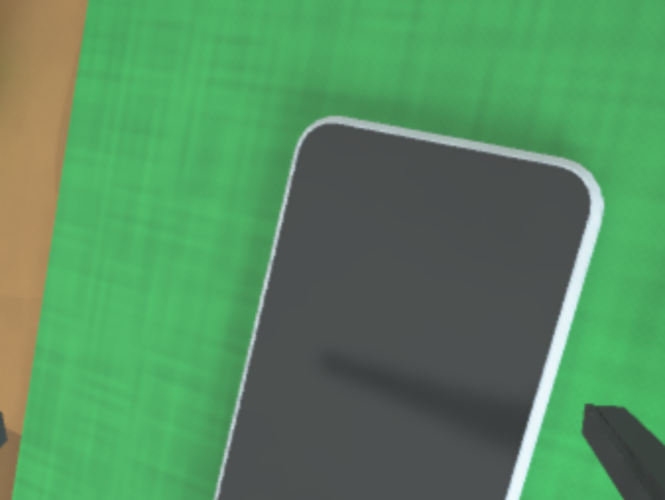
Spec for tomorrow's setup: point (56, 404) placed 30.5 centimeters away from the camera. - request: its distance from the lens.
22.6 centimeters
